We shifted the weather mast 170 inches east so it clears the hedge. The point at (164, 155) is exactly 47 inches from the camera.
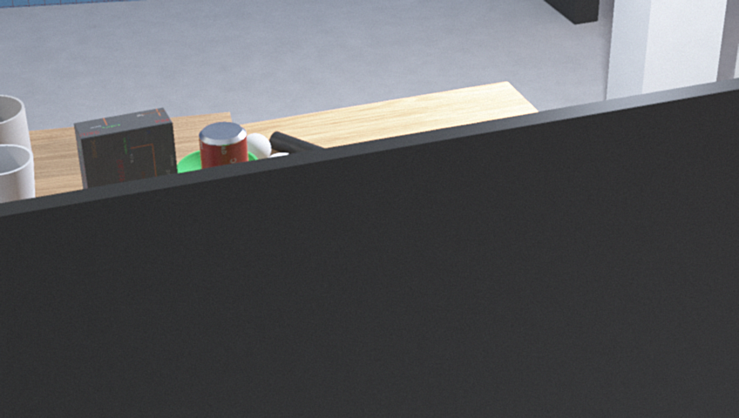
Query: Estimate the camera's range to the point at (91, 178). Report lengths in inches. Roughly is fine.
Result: 46 inches
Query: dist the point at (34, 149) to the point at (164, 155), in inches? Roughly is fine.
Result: 15 inches
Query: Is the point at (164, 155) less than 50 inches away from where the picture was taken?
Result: Yes
